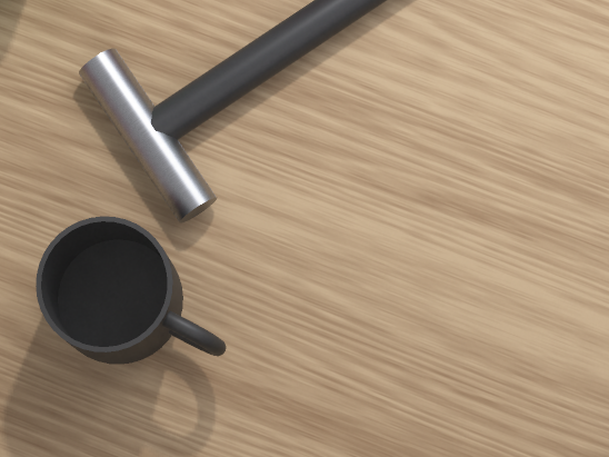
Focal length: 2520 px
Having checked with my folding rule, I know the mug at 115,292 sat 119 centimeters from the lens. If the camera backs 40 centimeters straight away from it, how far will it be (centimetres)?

159 centimeters

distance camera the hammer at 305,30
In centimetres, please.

roughly 119 centimeters

